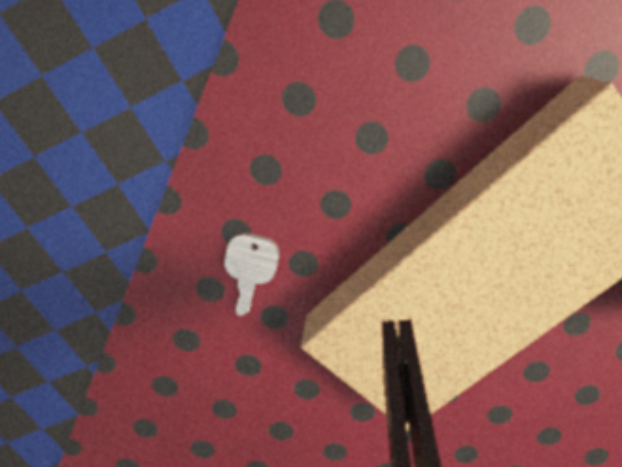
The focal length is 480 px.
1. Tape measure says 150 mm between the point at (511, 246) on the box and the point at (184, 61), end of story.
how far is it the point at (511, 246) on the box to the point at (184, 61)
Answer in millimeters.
150 mm
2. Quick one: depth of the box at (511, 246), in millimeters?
184 mm
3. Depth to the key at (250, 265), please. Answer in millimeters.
228 mm
